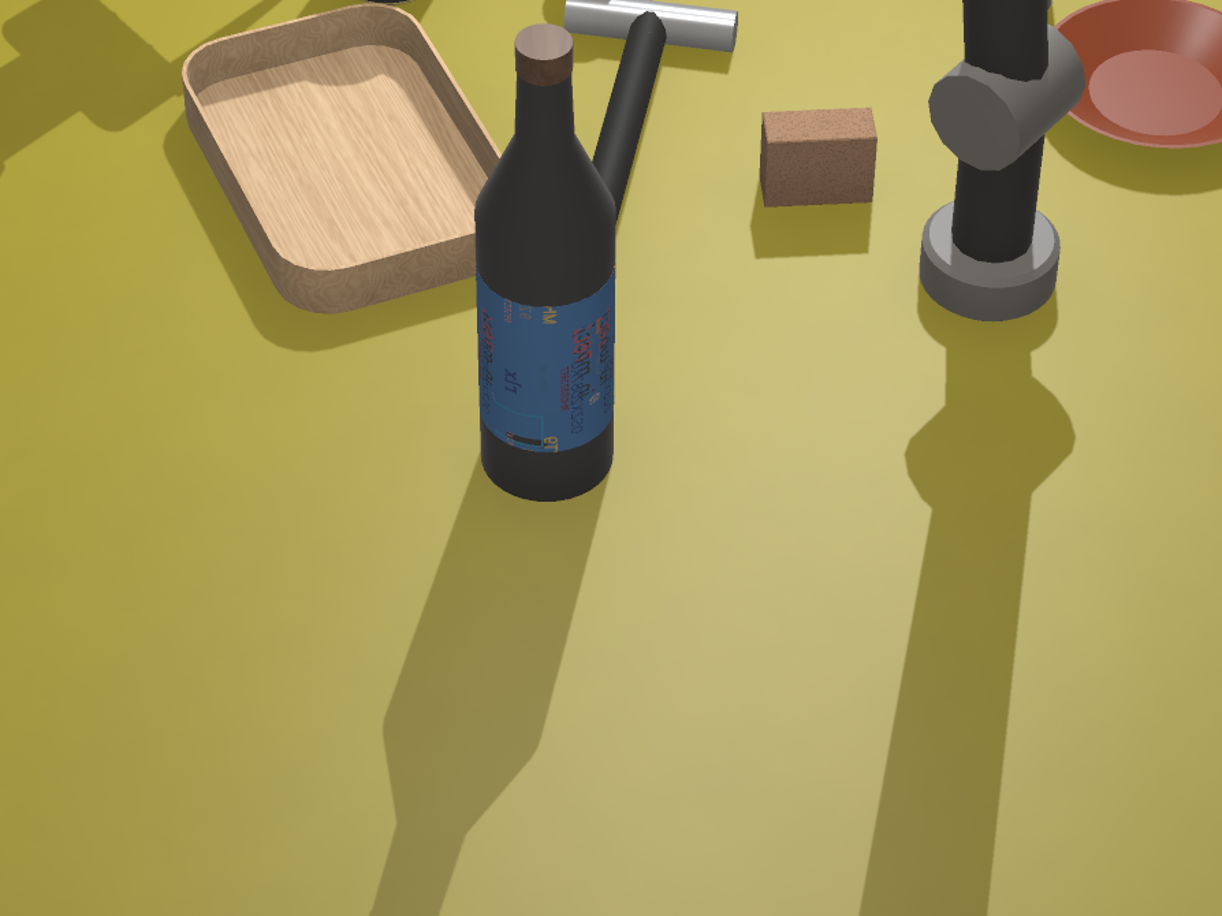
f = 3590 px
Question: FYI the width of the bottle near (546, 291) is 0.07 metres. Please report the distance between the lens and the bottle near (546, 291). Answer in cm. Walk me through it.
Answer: Actual size ≈ 7.0 cm (given)
Edge pixels: (476, 262), (614, 262)
Size in pixels = 614 - 476 = 138 px
Depth = focal length · actual size / size in pixels = 3590 · 7.0 / 138 = 182.1 cm
